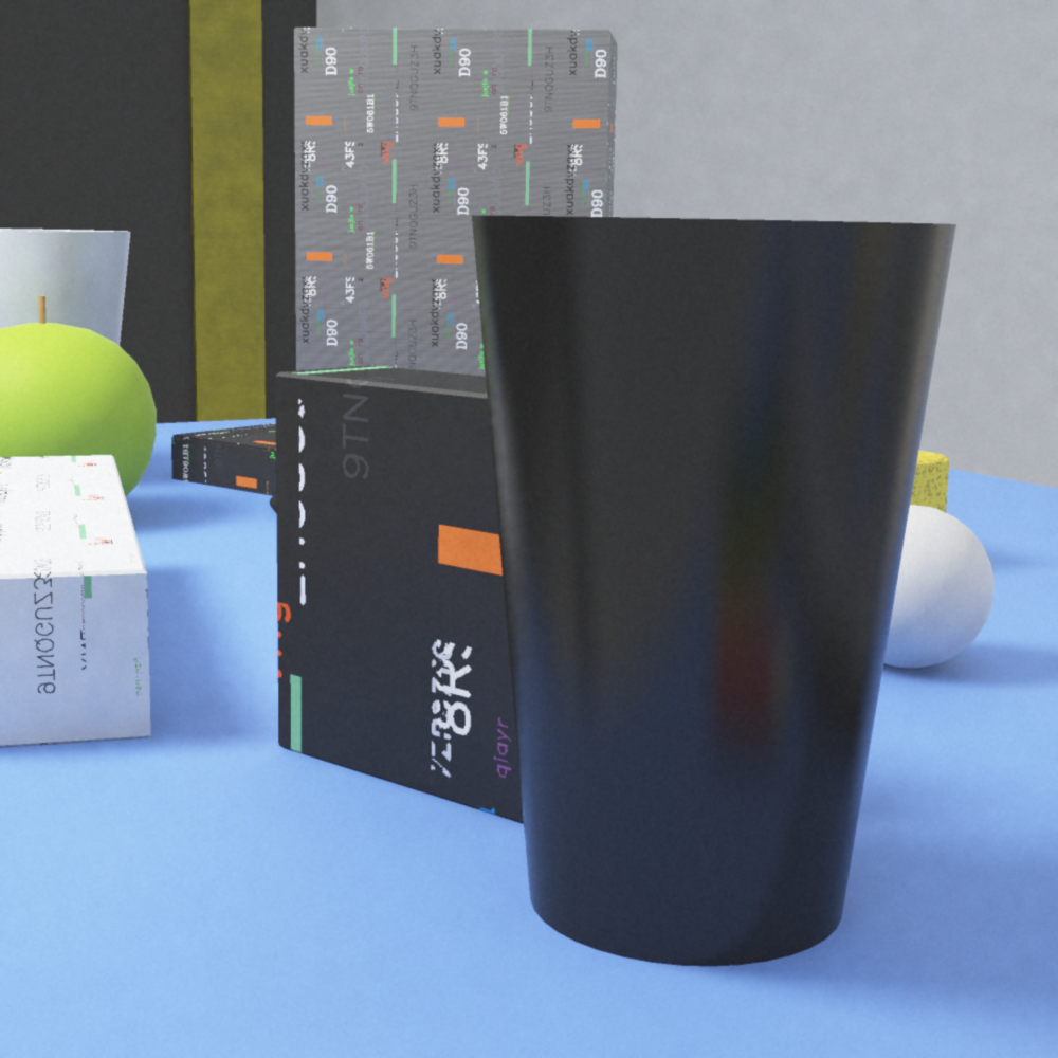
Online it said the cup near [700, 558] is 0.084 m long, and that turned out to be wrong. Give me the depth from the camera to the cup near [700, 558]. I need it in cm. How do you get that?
Real span ~ 11.5 cm
Edge pixels: (700, 965), (714, 219)
Apparent span = sqrt((714 - 700)**2 + (965 - 219)**2) = 746 px
Focal length ~ 1660 px
Distance = focal length * real span / apparent span = 1660 * 11.5 / 746 = 25.6 cm
